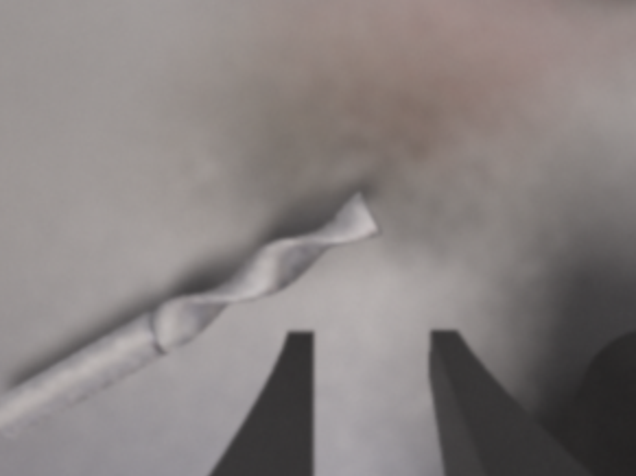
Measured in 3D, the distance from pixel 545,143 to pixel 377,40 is 40mm.
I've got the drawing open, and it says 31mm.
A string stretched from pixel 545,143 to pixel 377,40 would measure 31mm.
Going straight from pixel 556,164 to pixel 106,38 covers 72mm.
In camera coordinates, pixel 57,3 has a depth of 115mm.
